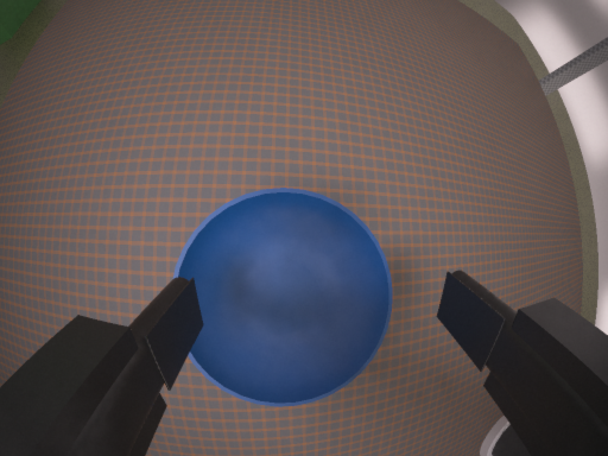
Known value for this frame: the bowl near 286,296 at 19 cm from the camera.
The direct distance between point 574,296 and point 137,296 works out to 79 cm.
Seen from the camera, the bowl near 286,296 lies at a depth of 19 cm.
